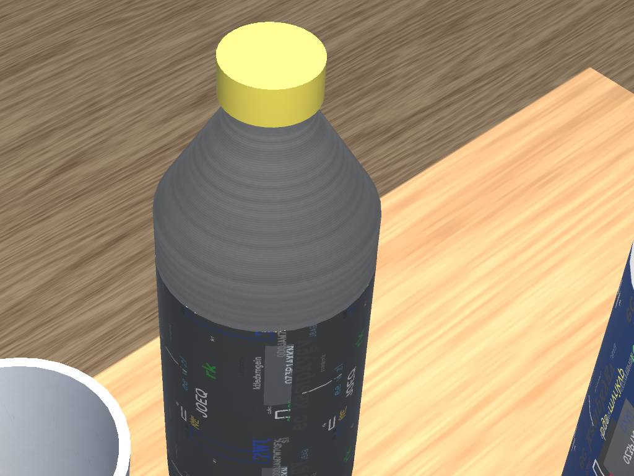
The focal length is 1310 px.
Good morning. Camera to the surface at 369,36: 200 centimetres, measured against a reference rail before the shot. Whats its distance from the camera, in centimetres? 200
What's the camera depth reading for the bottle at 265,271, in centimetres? 39
